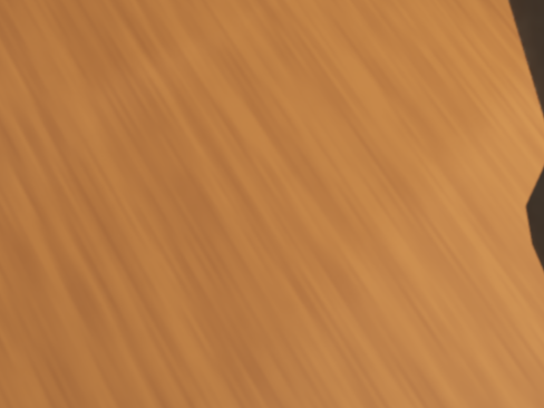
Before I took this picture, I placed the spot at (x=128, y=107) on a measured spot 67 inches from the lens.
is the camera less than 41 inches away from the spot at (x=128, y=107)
No.
